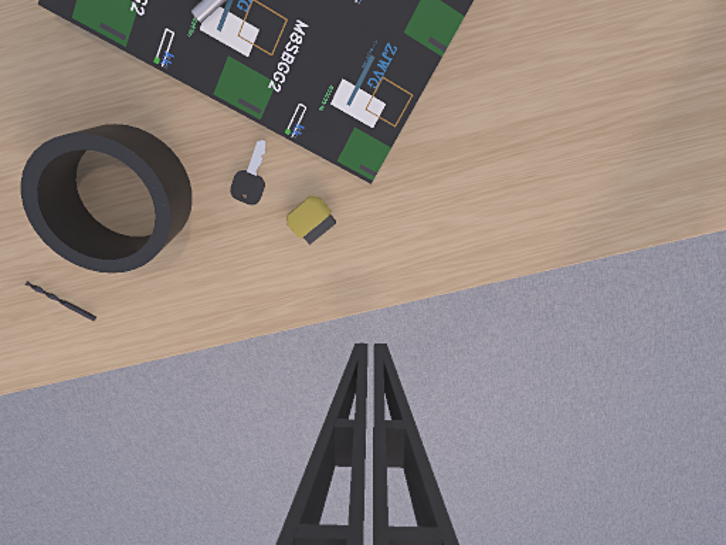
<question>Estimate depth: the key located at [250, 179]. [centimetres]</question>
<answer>35 cm</answer>
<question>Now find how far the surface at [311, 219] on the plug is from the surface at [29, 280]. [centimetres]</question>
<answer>24.2 cm</answer>
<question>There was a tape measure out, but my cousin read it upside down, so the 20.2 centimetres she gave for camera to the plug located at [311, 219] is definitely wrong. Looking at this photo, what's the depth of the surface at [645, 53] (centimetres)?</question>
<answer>32.5 cm</answer>
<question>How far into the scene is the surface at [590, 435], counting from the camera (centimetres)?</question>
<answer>155.8 cm</answer>
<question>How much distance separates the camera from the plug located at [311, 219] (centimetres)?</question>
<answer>35.6 cm</answer>
